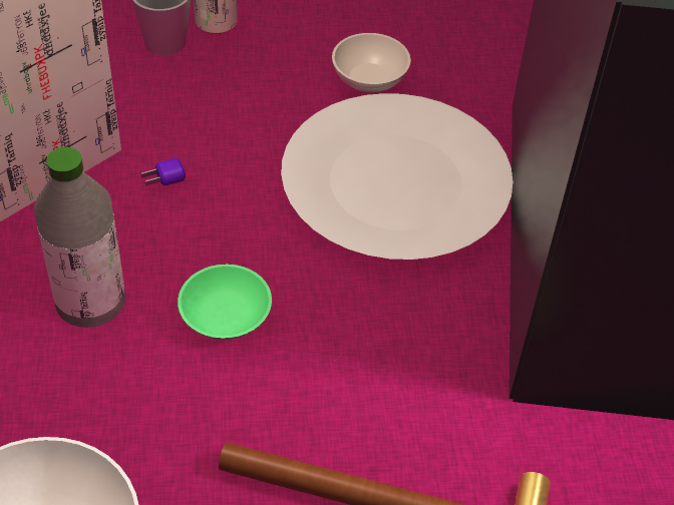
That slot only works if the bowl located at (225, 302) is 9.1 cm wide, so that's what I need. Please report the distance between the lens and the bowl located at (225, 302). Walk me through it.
True span ≈ 9.1 cm
Edges: (178, 302), (271, 302)
Apparent span = 271 - 178 = 93 px
Focal length ≈ 1180 px
Distance = focal length * true span / apparent span = 1180 * 9.1 / 93 = 115.5 cm
